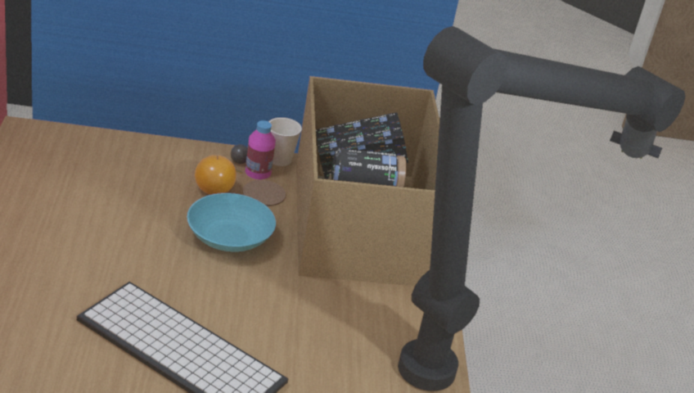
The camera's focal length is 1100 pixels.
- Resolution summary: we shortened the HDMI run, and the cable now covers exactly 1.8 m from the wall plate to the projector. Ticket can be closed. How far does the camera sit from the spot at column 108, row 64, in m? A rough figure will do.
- Maybe 2.7 m.
